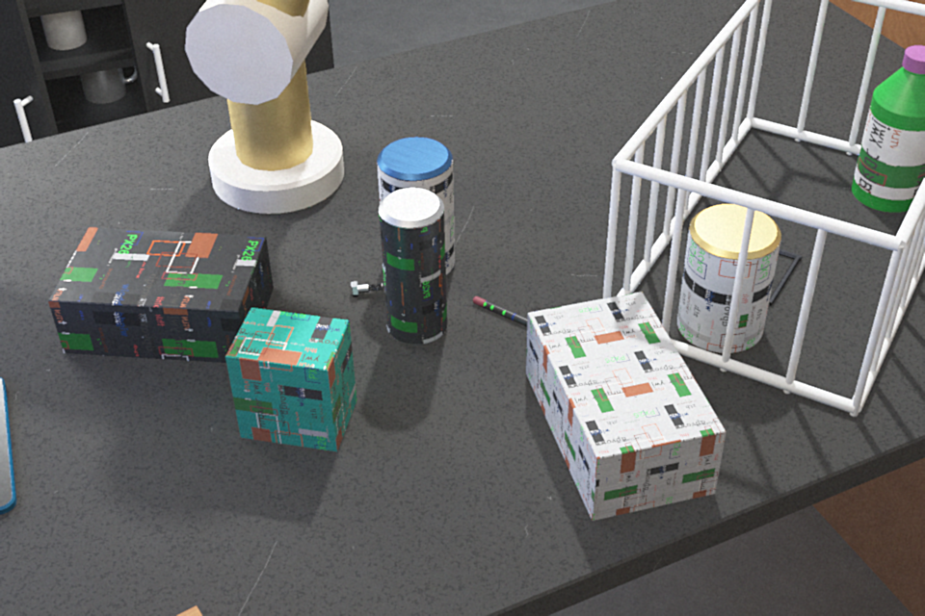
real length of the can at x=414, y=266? 5.5 in
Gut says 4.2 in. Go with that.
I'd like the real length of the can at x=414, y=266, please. 5.5 in
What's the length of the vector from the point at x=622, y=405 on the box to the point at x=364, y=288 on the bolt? 12 in
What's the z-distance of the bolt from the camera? 43.6 in
